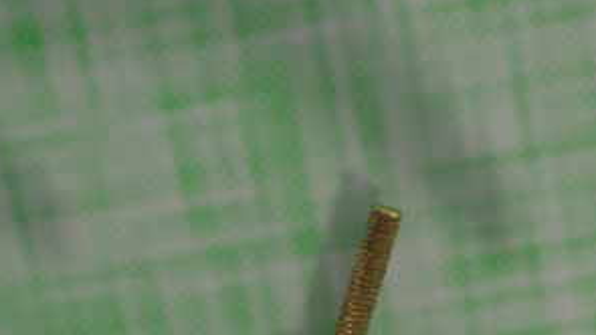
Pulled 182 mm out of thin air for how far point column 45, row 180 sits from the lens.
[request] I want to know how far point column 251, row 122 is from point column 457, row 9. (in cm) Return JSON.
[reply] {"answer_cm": 4.2}
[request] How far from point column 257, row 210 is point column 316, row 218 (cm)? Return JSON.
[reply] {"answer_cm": 1.1}
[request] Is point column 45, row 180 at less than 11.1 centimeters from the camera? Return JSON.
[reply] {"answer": false}
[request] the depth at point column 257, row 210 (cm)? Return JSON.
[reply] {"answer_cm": 14.4}
